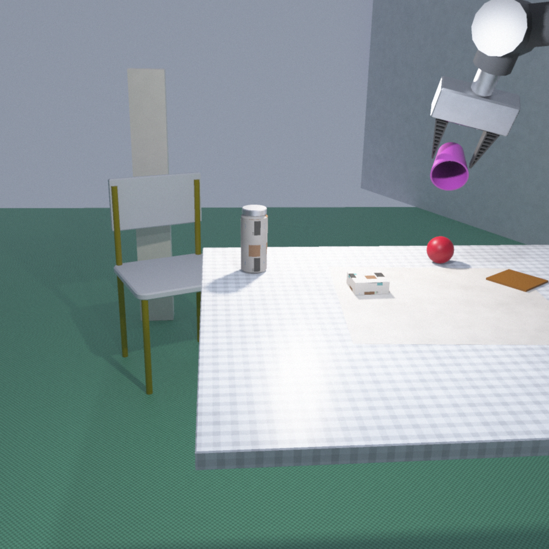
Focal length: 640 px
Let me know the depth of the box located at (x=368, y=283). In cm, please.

137 cm

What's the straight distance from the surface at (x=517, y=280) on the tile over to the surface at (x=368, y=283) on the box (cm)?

37.1 cm

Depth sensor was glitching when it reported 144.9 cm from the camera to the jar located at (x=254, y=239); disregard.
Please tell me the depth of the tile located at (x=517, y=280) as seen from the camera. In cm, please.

147 cm

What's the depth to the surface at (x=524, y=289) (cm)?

141.7 cm

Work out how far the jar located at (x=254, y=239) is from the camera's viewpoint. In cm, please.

145.7 cm

